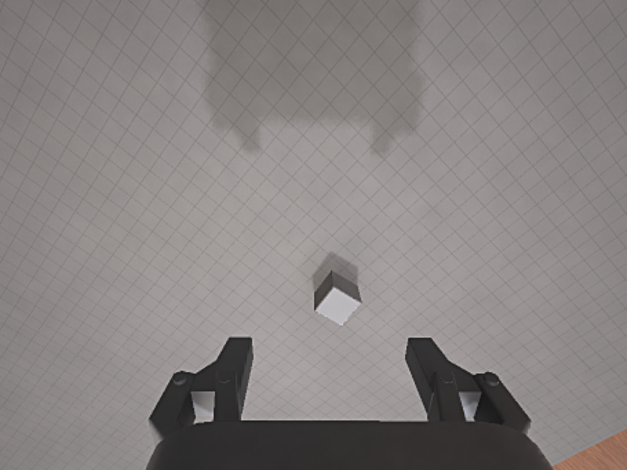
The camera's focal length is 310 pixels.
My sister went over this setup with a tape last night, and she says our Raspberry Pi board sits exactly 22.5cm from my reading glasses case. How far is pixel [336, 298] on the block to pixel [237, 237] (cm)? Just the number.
8
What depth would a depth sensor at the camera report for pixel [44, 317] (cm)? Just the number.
24
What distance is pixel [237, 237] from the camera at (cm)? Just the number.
21.6
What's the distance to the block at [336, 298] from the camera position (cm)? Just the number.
20.7
